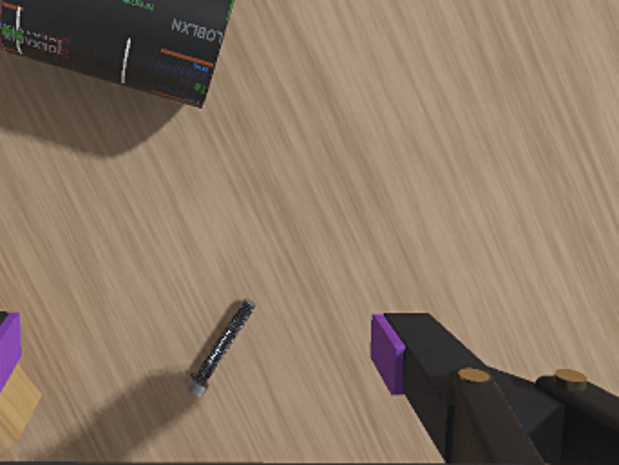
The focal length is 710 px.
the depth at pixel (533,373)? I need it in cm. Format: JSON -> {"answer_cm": 21.4}
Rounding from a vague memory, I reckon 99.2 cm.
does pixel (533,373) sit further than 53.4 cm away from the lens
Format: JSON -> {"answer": false}
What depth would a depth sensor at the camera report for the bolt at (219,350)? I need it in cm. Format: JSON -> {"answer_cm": 19.6}
